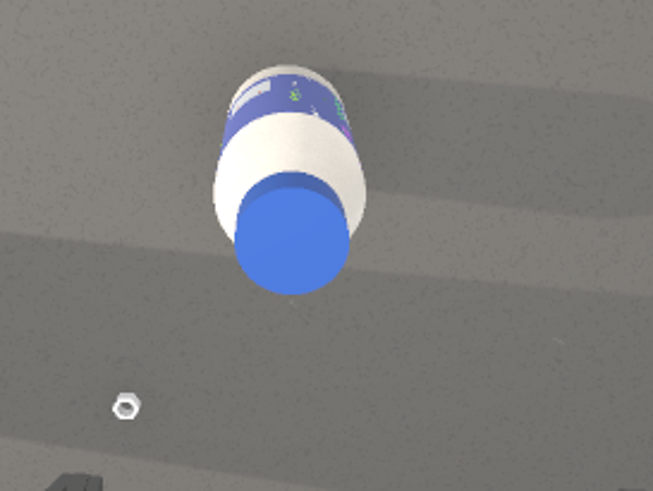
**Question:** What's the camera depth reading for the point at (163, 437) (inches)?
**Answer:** 15.3

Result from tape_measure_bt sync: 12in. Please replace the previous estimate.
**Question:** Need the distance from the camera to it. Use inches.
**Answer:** 12

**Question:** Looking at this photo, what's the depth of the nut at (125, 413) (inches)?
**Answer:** 11.7

